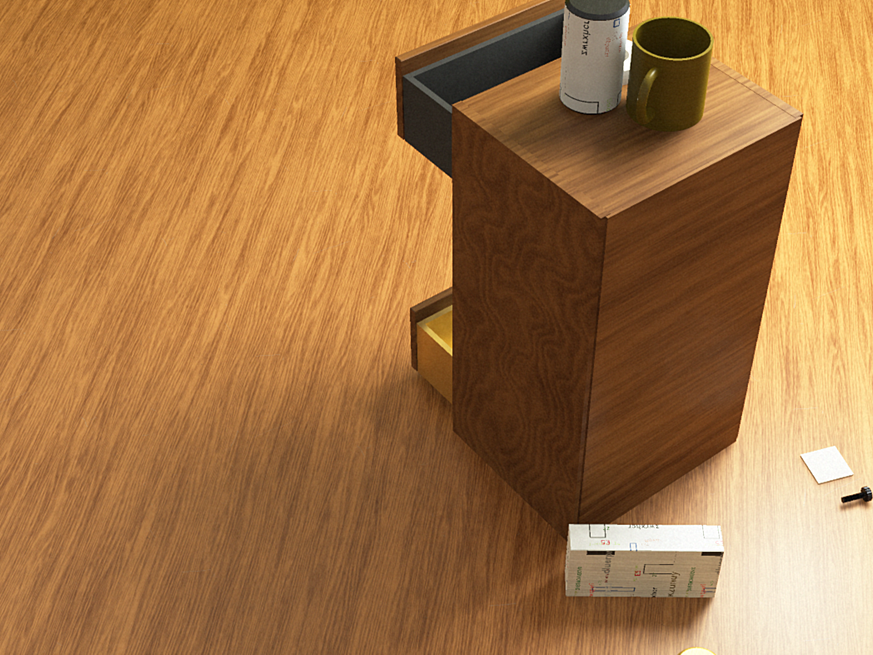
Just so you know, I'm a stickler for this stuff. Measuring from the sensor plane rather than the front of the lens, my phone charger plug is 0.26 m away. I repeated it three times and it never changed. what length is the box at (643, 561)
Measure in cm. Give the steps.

Distance from the camera ≈ 164.3 cm
Endpoints: (566, 560), (721, 561)
Span in the image = √((721 - 566)² + (561 - 560)²) = 155 px
Focal length ≈ 1430 px
True span = distance from the camera × span in the image / focal length = 164.3 × 155 / 1430 = 17.8 cm
